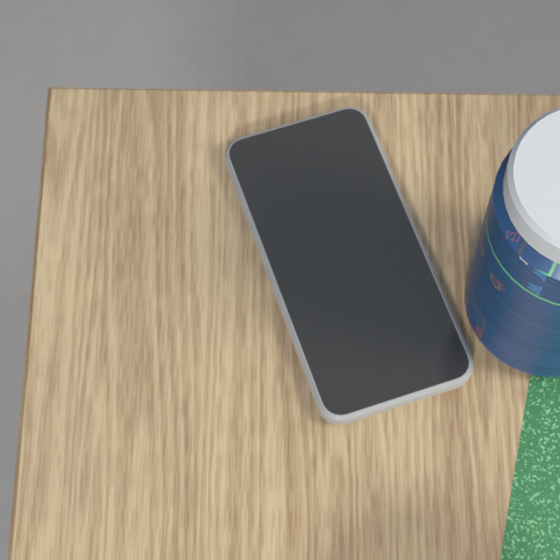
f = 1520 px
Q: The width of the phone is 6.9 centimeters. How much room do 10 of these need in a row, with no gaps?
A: 69 centimeters
